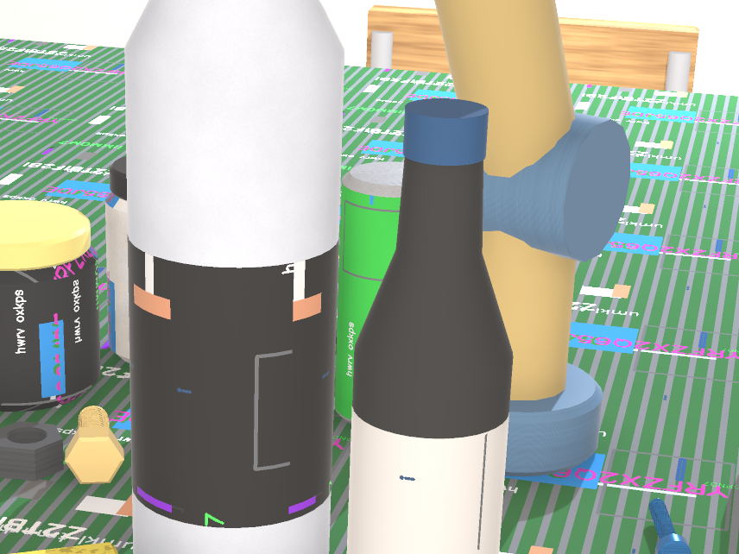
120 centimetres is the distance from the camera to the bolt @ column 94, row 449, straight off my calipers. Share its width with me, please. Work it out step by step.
Depth: about 120.0 cm, as given
Endpoints: (64, 460), (114, 437)
Span in pixels = sqrt((114 - 64)^2 + (460 - 437)^2) = 55 px
Focal length: about 1830 px
Real span = depth * span in pixels / focal length = 120.0 * 55 / 1830 = 3.6 cm
